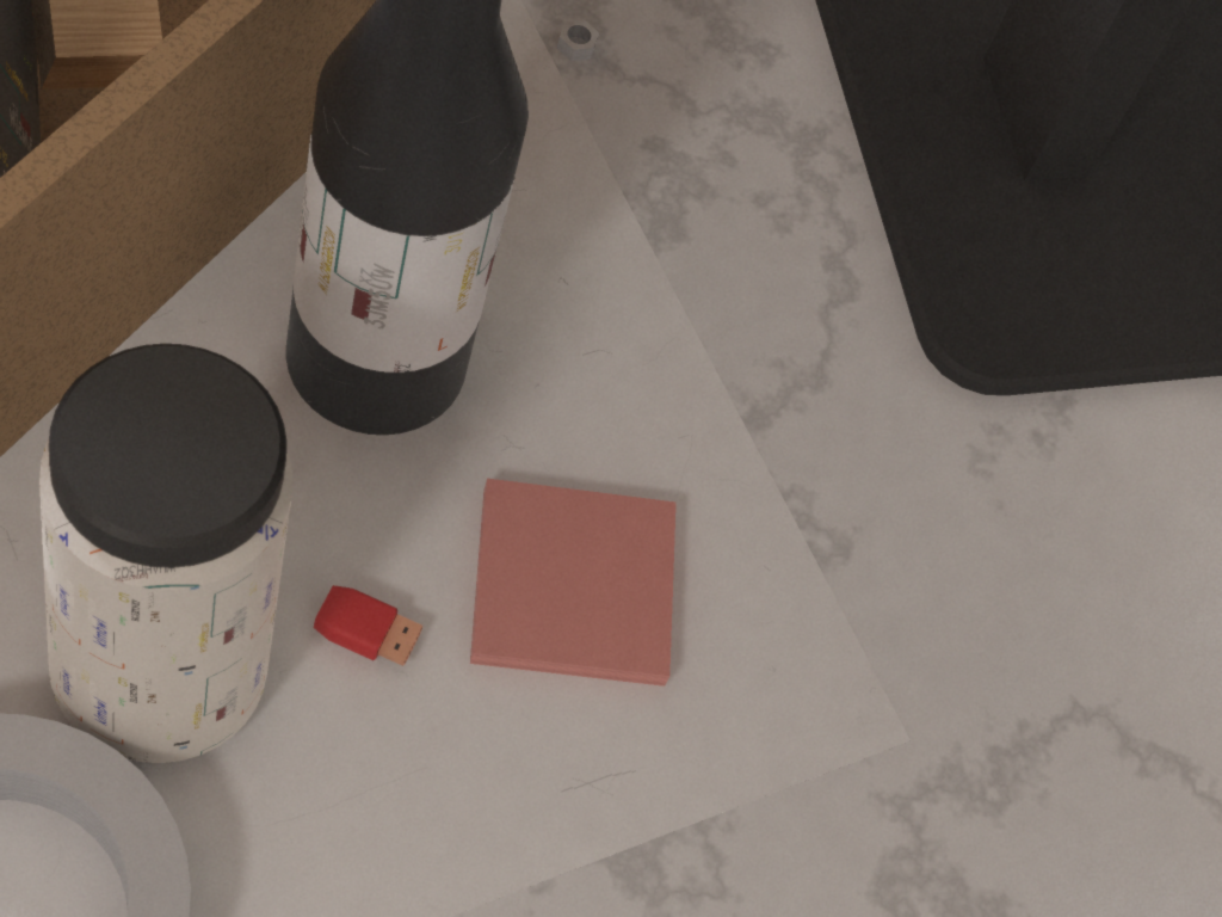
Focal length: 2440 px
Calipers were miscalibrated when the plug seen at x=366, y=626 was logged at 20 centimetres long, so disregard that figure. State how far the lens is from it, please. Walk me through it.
Physical size ≈ 3.1 cm
Opposite edges: (322, 605), (413, 647)
Size in pixels = √((413 - 322)² + (647 - 605)²) = 100 px
Depth = focal length × physical size / size in pixels = 2440 × 3.1 / 100 = 75.6 cm
